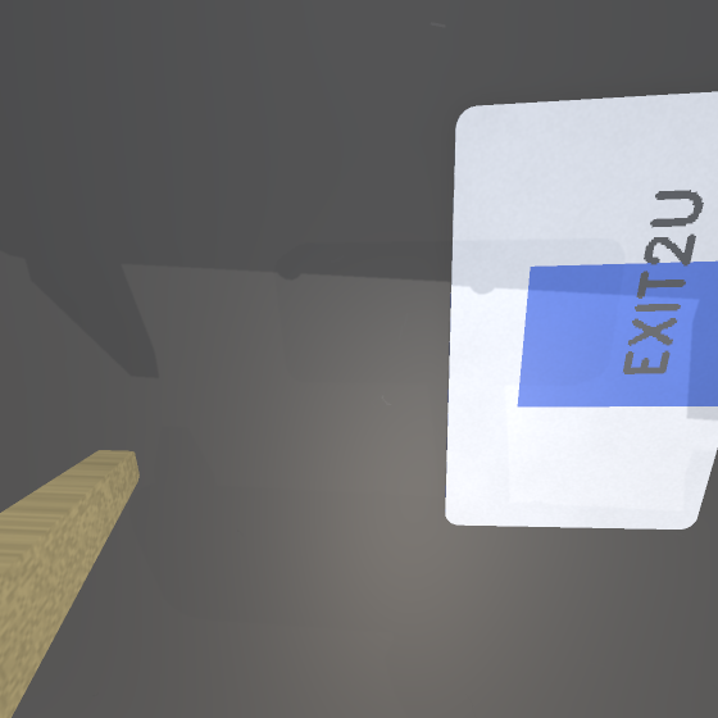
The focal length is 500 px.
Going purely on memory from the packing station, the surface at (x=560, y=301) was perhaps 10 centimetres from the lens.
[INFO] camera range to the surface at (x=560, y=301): 9.1 centimetres.
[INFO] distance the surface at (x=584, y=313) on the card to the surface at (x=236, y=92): 7.2 centimetres.
